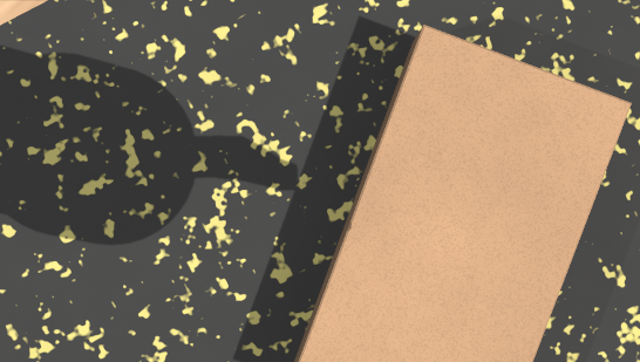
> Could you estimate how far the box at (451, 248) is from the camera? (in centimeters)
31.4 cm
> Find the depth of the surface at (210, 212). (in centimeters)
39 cm
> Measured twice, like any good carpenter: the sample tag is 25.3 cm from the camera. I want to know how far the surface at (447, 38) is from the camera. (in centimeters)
30.7 cm
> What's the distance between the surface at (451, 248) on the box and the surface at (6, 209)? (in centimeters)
22.5 cm
